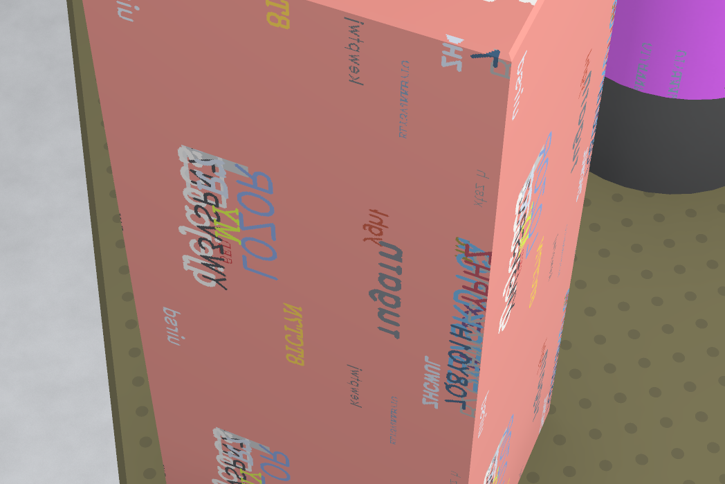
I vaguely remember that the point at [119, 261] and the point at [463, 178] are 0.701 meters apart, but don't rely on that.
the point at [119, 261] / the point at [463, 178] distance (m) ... 0.215
